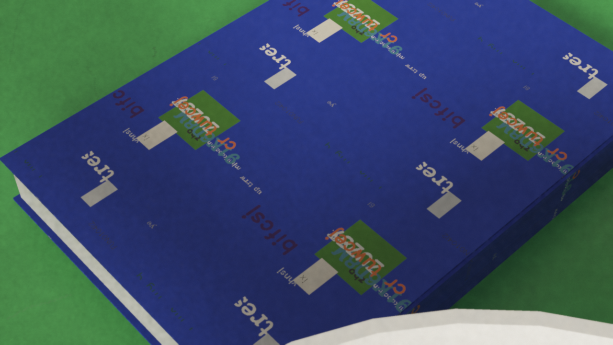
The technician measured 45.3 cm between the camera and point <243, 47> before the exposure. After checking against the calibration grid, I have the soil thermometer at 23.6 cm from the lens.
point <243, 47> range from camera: 45.3 cm
